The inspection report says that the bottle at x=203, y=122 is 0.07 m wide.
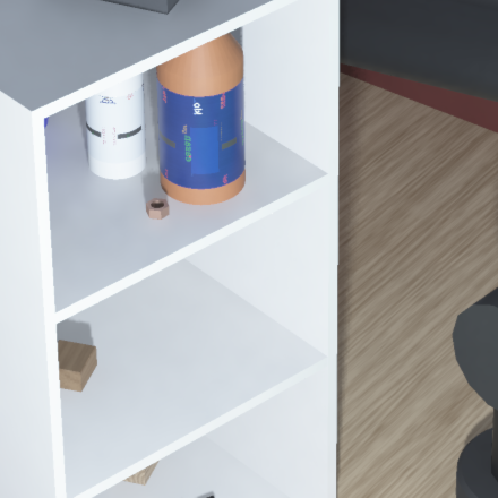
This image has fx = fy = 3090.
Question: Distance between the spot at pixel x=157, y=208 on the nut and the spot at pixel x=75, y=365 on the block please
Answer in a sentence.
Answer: It comes to 0.2 m.

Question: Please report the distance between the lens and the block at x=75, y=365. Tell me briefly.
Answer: 2.69 m.

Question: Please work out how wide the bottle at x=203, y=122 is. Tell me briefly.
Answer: 0.07 m

